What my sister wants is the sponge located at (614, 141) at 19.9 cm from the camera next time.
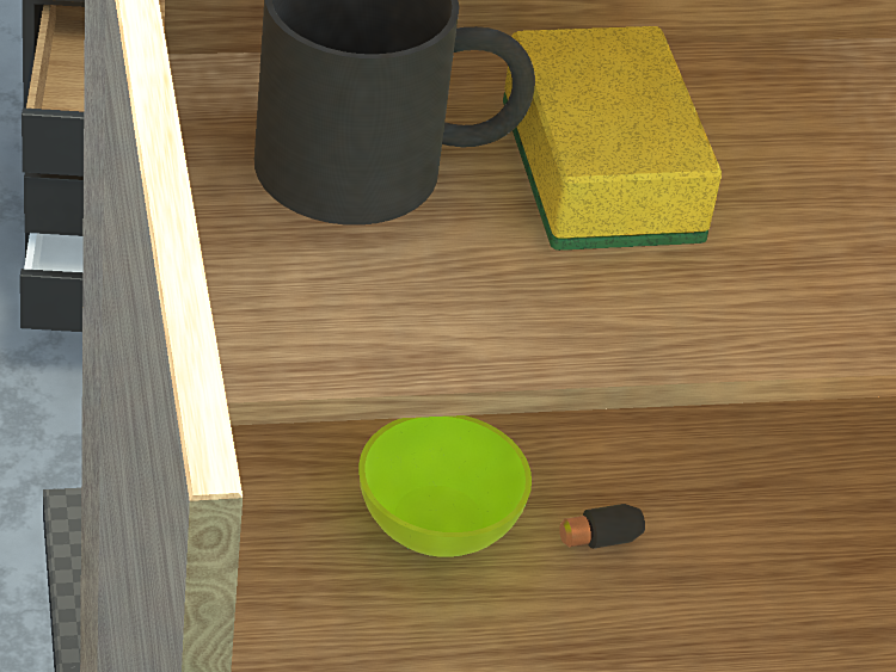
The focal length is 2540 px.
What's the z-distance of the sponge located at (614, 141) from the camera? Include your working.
Physical size ≈ 8.6 cm
Edge pixels: (517, 141), (704, 132)
Size in pixels = √((704 − 517)² + (141 − 132)²) = 187 px
Depth = focal length × physical size ÷ size in pixels = 2540 × 8.6 ÷ 187 = 116.8 cm
